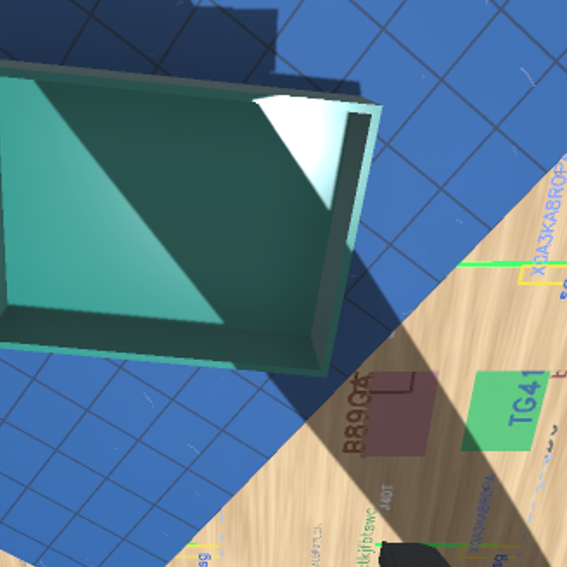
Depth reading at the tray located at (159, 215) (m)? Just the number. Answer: 0.352
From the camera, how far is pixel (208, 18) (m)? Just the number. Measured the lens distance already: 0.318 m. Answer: 0.318
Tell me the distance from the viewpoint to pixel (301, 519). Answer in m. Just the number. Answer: 0.456
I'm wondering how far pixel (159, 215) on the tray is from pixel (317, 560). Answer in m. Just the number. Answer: 0.303
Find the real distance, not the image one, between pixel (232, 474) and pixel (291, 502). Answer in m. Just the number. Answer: 0.051
